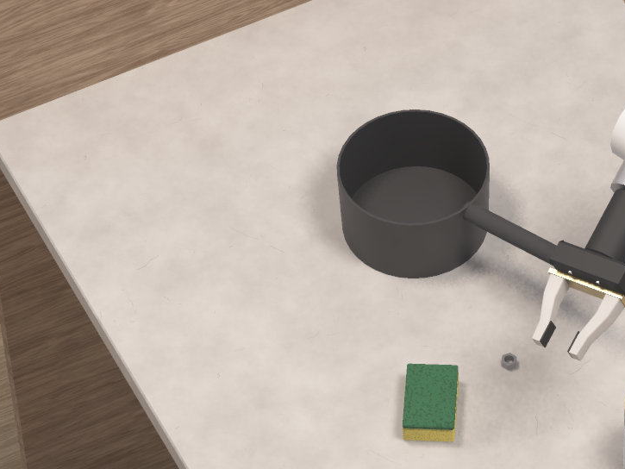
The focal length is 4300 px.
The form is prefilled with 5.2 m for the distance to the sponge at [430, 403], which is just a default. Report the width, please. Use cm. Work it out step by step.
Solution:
Distance from the camera ≈ 464.9 cm
Endpoints: (404, 401), (456, 403)
Size in pixels = √((456 − 404)² + (403 − 401)²) = 52 px
Physical size = distance from the camera × size in pixels / focal length = 464.9 × 52 / 4300 = 5.6 cm
